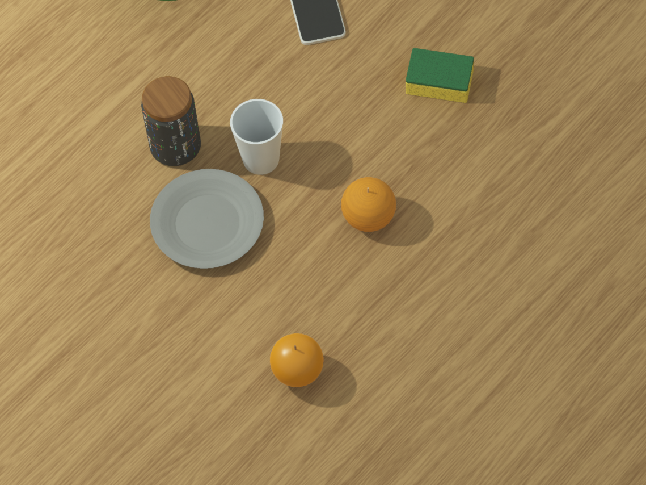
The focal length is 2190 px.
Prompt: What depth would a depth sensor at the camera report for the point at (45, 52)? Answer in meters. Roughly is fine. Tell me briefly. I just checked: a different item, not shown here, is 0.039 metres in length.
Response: About 3.3 metres from the camera.

